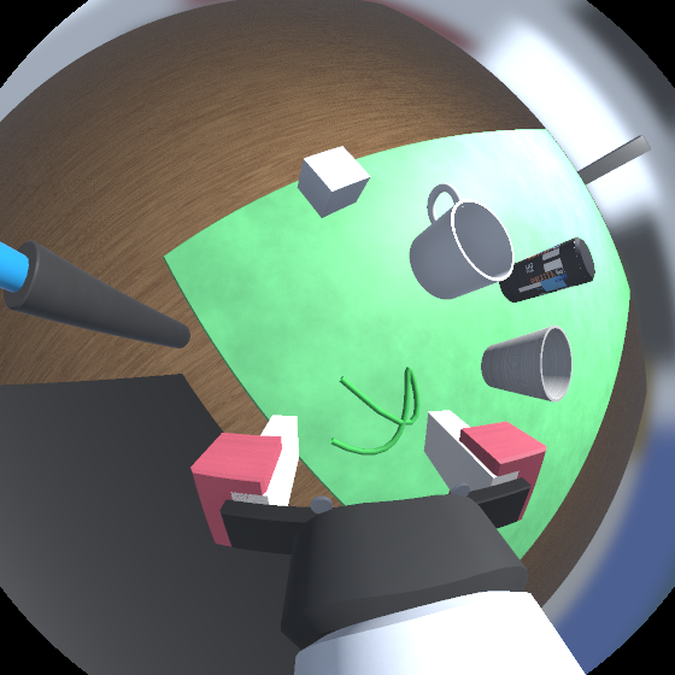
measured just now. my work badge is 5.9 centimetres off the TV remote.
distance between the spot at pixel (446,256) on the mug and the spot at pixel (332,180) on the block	12.5 centimetres
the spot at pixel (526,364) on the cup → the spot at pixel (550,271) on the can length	11.8 centimetres
